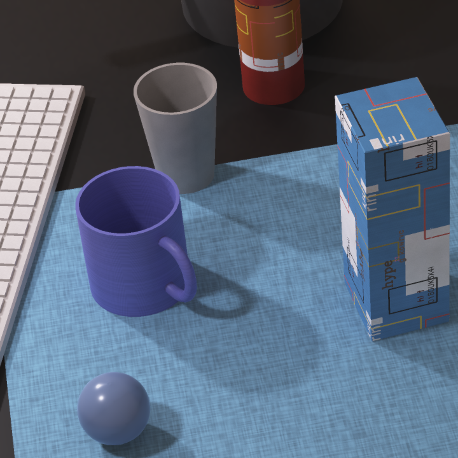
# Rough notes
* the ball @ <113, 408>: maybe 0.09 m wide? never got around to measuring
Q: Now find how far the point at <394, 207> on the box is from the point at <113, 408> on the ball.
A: 0.26 m
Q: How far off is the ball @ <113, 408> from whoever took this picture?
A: Estimated at 1.36 m.
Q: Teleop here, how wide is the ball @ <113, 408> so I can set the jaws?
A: roughly 0.06 m
